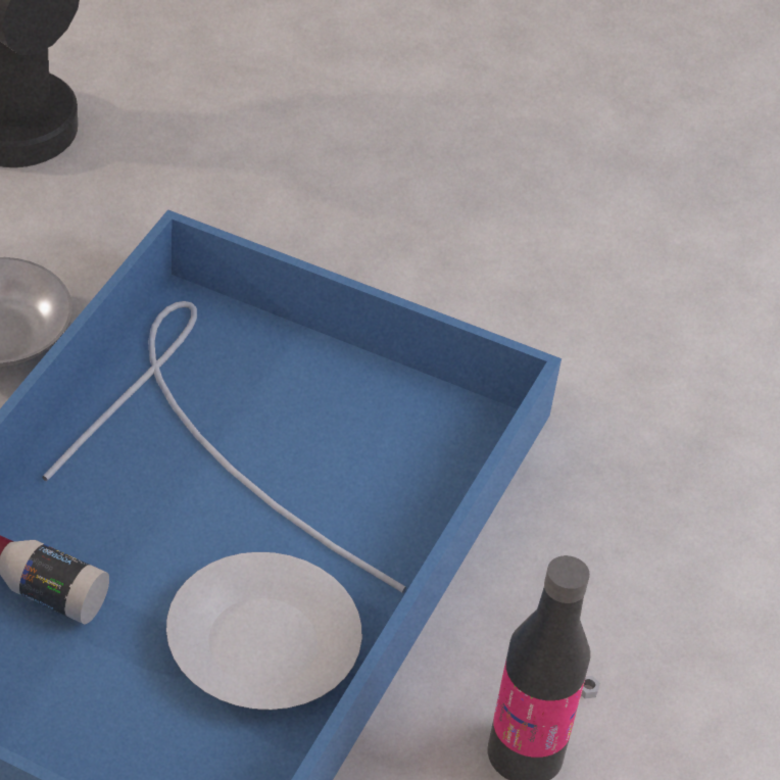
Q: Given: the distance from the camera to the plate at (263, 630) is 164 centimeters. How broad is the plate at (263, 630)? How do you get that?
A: Distance from the camera ≈ 164.0 cm, as given
Opposite edges: (166, 630), (360, 630)
Span in pixels = 360 − 166 = 194 px
Focal length ≈ 2080 px
Actual span = distance from the camera × span in pixels ÷ focal length = 164.0 × 194 ÷ 2080 = 15.3 cm
